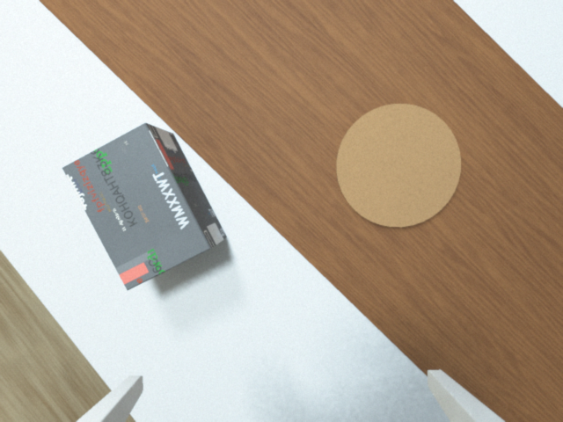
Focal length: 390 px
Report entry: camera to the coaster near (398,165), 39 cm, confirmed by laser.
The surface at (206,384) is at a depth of 42 cm.
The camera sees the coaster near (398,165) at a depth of 39 cm.
